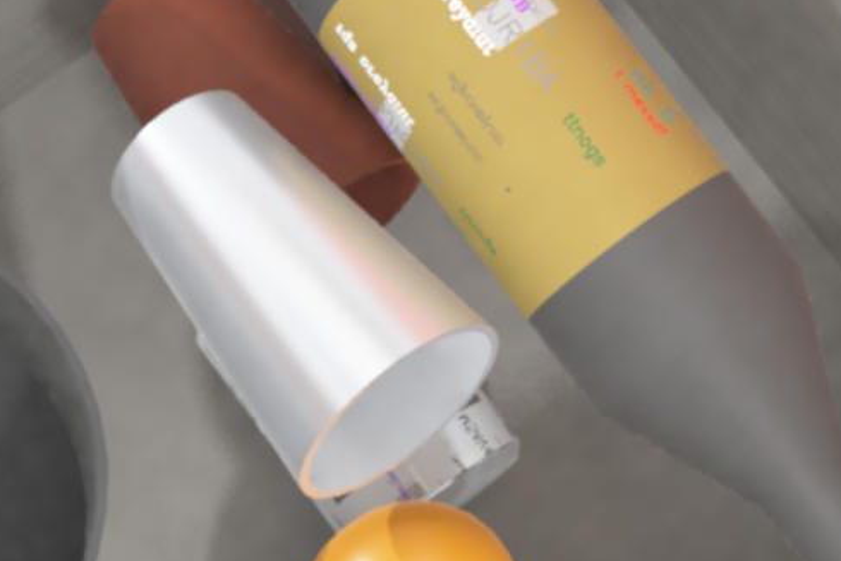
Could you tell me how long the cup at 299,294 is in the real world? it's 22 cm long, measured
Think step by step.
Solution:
True size ≈ 22.0 cm (your figure)
So the length is 22.0 cm.
